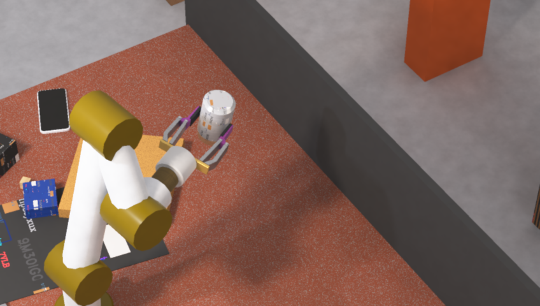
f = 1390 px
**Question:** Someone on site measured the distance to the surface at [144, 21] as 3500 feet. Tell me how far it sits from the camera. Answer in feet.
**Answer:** Roughly 16.2 feet. The 3500 feet figure must have the wrong number or unit.

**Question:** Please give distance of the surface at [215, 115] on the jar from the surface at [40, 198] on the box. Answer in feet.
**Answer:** 1.7 feet

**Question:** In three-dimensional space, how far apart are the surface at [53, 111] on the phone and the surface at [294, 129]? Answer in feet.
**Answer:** 1.9 feet

